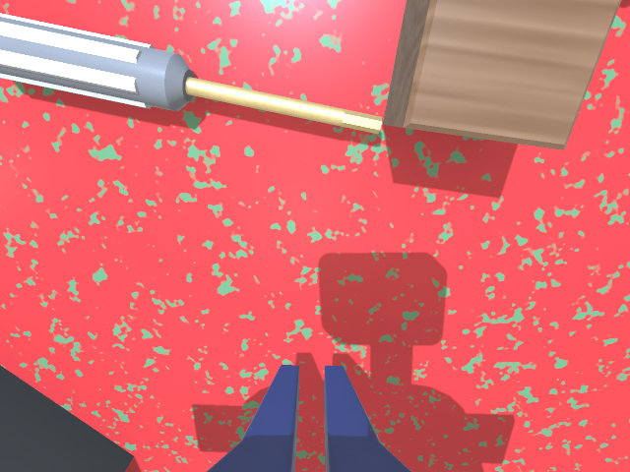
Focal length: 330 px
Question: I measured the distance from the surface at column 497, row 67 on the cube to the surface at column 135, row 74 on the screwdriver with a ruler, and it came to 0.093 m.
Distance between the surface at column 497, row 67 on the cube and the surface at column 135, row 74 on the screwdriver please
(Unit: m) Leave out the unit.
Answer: 0.093

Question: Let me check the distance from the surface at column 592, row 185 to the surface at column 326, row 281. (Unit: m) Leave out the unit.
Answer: 0.099

